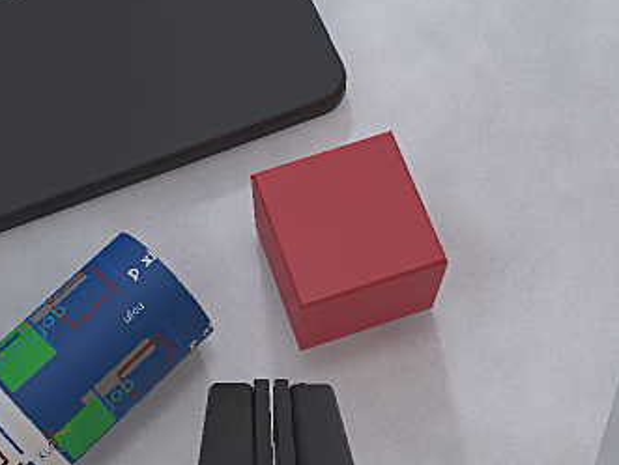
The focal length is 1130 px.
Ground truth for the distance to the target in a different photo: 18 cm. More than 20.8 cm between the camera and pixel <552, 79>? yep
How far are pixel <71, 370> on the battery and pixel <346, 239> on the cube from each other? 6.9 cm
